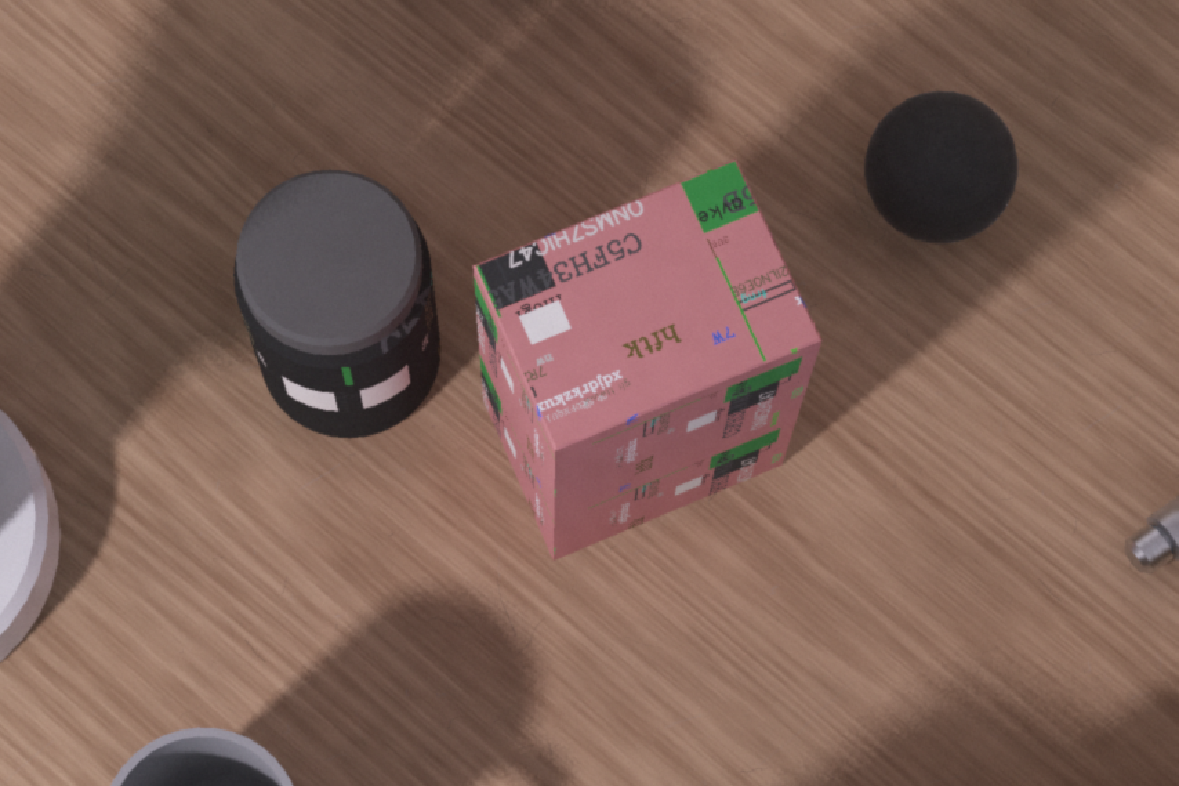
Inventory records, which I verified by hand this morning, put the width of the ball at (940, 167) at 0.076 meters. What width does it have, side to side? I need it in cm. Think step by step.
Real size = 7.6 cm, as given
So the width is 7.6 cm.
